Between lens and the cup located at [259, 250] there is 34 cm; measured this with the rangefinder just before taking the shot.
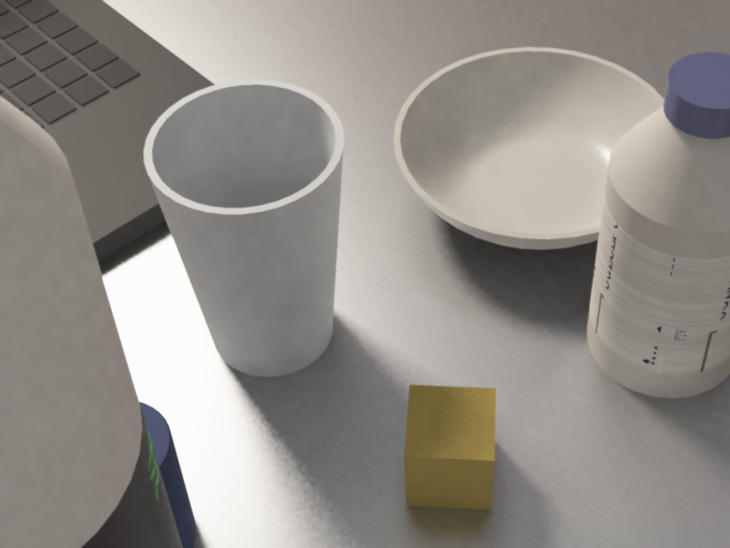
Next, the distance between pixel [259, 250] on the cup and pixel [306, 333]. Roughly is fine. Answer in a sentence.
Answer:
It comes to 5 cm.
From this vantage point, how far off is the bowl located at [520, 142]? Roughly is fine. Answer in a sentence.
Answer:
The camera is 45 cm from the bowl located at [520, 142].
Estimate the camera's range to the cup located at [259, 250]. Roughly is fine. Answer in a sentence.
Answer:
It's 34 cm, as stated.
